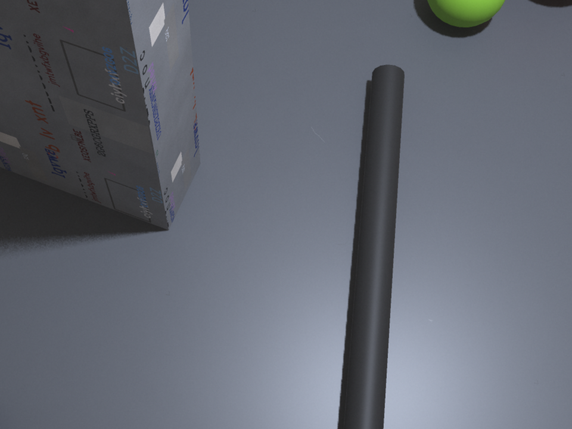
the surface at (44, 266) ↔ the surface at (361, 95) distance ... 11 inches
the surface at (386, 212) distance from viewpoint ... 21 inches
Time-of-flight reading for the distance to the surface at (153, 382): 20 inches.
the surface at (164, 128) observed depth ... 18 inches
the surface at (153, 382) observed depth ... 20 inches
